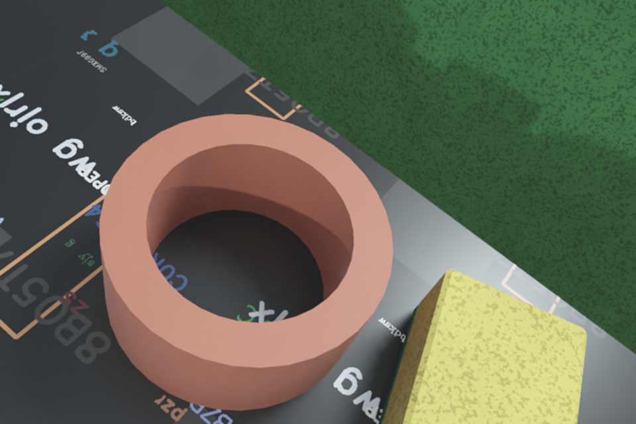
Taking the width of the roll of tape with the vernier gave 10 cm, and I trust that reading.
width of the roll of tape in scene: 10 cm
